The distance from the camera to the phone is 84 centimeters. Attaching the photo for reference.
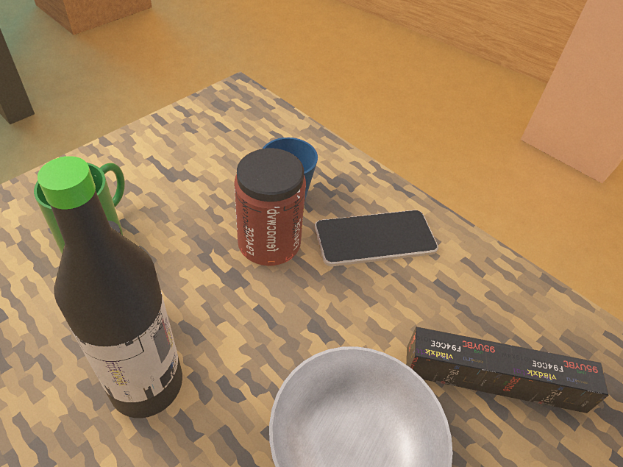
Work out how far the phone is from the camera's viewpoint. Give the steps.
Distance ≈ 84.0 cm (from the question)
Answer: 84.0 cm
